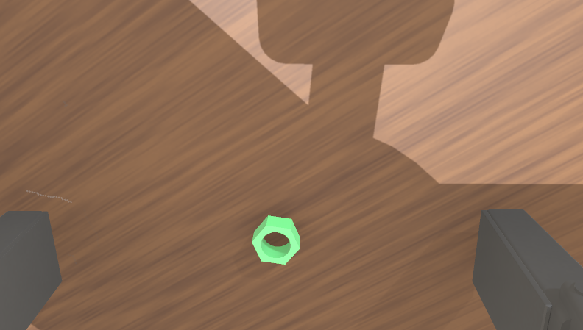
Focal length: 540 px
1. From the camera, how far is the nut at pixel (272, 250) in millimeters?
Seen from the camera, the nut at pixel (272, 250) lies at a depth of 128 millimeters.
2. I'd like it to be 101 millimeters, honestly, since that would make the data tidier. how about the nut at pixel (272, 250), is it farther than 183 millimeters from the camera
No.
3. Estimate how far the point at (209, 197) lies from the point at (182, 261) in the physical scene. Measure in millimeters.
Between the point at (182, 261) and the point at (209, 197), the distance is 19 millimeters.
